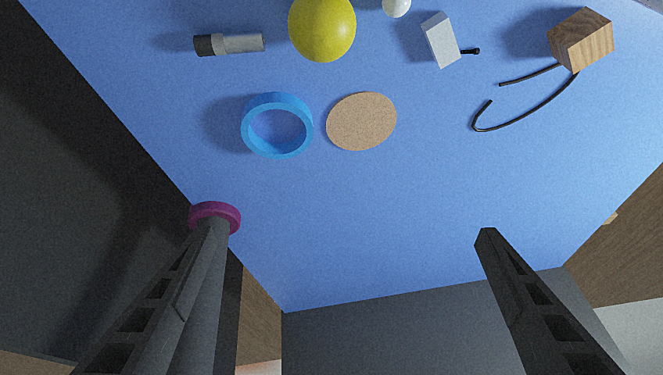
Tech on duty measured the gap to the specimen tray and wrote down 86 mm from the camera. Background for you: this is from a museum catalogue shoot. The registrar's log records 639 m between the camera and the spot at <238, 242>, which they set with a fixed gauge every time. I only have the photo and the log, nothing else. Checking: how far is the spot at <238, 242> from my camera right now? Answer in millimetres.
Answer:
639 m can't be right. It looks like about 639 mm.
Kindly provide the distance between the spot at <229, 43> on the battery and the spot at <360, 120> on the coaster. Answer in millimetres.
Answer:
193 mm
